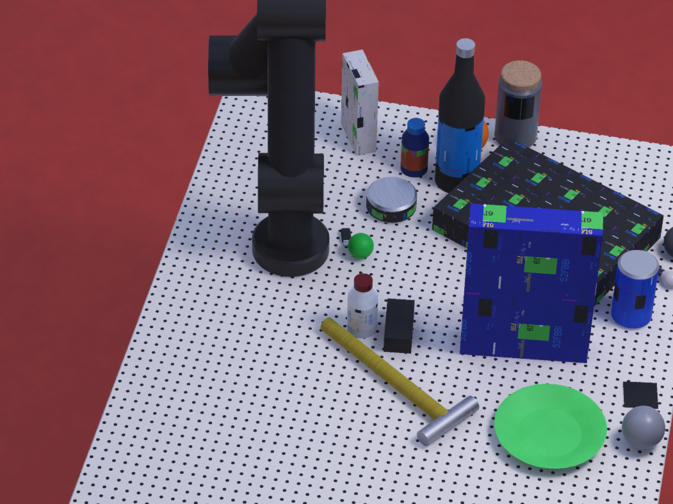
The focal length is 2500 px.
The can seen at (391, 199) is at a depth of 418 cm.
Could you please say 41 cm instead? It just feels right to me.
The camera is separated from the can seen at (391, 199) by 418 cm.
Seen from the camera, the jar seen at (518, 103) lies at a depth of 424 cm.
